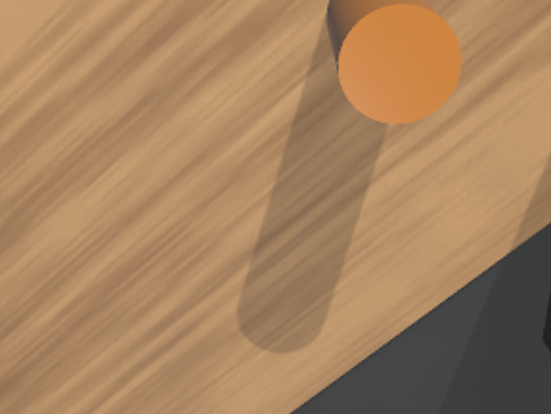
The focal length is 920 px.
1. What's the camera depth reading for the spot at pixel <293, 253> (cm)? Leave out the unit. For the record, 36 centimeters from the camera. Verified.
36
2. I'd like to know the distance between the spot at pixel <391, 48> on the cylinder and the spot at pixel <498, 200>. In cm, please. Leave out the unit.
11.8
